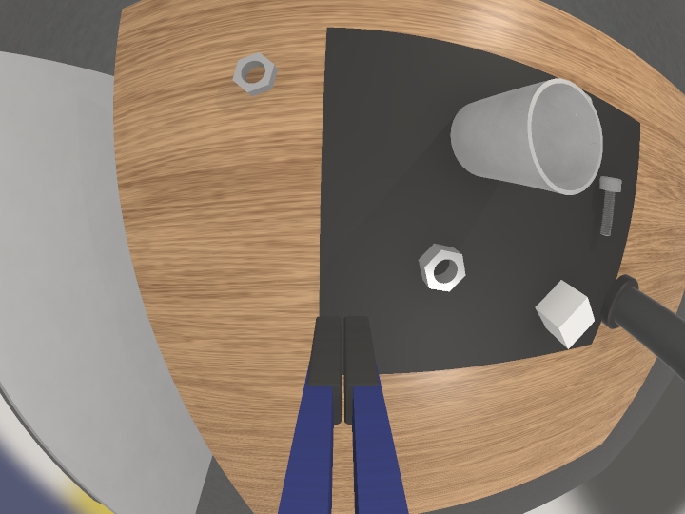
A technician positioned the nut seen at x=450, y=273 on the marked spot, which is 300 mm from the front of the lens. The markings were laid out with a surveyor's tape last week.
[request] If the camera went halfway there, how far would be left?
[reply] 150 mm
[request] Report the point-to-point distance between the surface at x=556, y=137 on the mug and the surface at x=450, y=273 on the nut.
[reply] 181 mm
